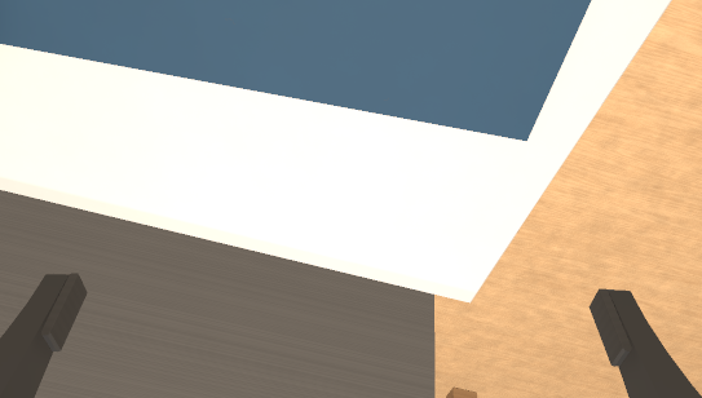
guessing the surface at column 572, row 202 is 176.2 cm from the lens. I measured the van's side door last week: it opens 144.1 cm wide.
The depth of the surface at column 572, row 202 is 163.4 cm.
